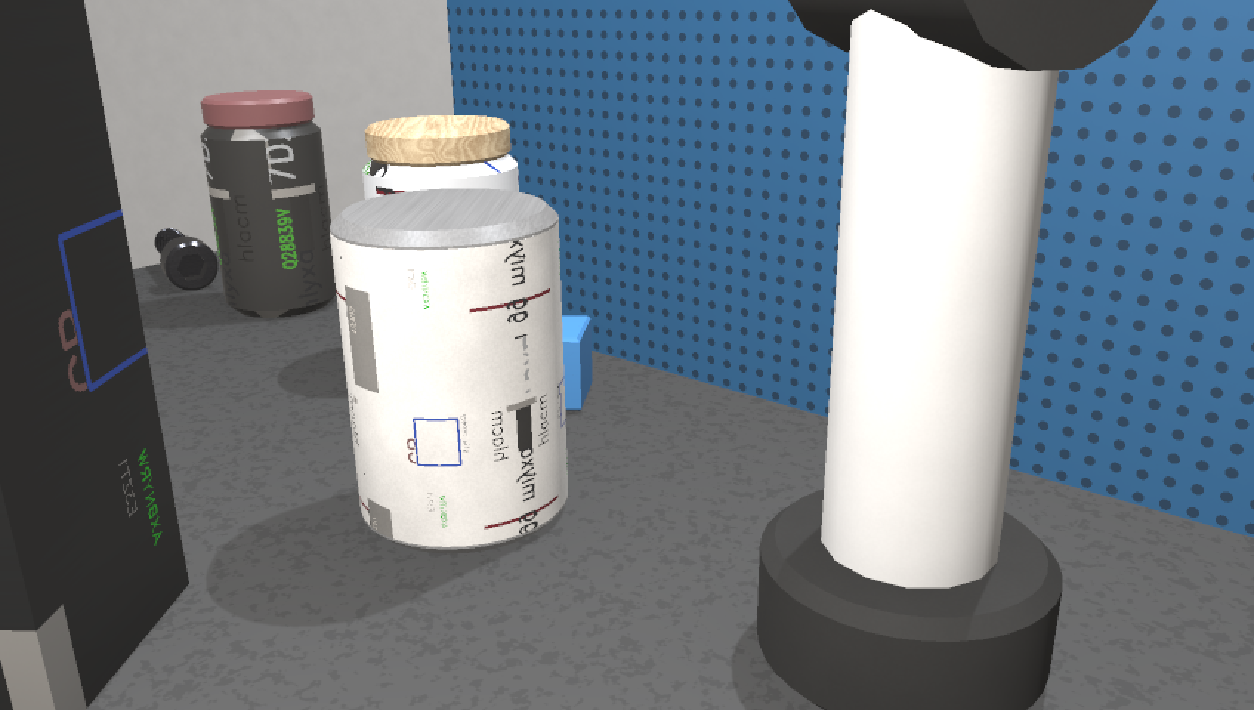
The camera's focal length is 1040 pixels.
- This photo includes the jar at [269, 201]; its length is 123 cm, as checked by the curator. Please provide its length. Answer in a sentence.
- I think there's been a mix-up: it looks like 123 mm, not 123 cm.
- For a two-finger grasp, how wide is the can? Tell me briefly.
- Roughly 70 mm.
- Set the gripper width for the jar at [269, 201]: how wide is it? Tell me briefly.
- Looks like 62 mm.
